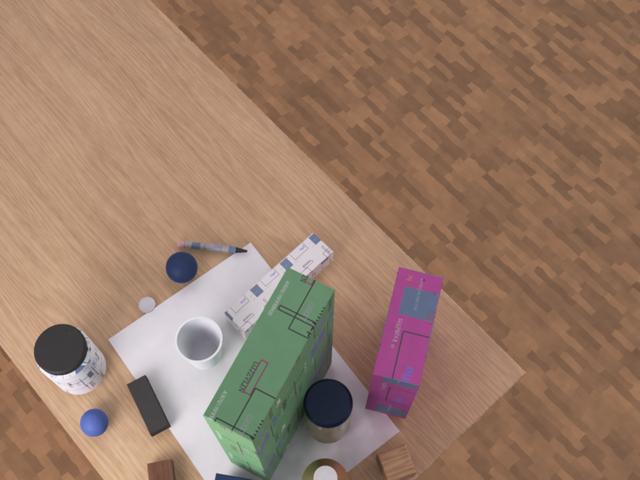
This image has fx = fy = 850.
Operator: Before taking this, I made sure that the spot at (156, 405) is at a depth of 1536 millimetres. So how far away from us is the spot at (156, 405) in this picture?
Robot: 1536 millimetres
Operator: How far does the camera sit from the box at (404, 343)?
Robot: roughly 1348 millimetres
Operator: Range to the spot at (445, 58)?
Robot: roughly 2780 millimetres
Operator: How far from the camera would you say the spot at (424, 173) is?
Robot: roughly 2614 millimetres
